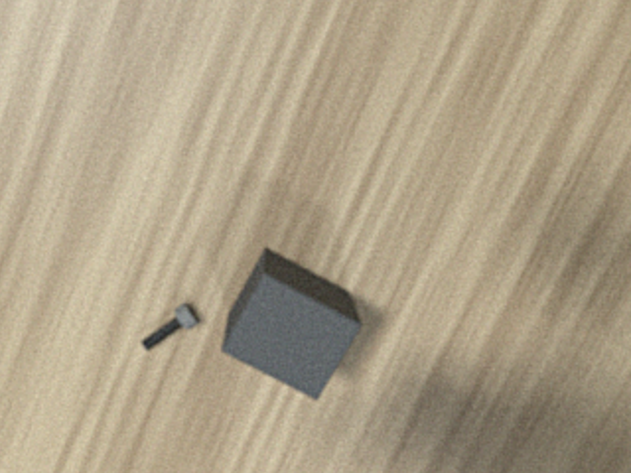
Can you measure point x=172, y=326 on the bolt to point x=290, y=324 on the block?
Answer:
69 mm
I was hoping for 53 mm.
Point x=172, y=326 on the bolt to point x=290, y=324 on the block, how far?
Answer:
69 mm
